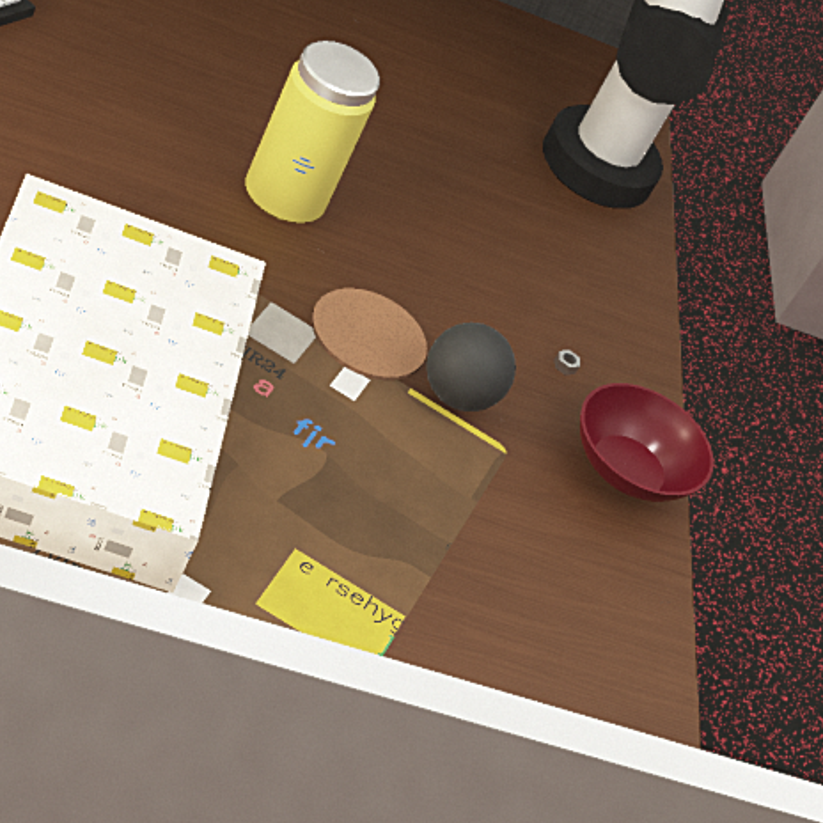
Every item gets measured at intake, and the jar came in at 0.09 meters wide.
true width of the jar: 0.09 meters
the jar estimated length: 0.2 meters
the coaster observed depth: 2.09 meters
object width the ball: 0.09 meters
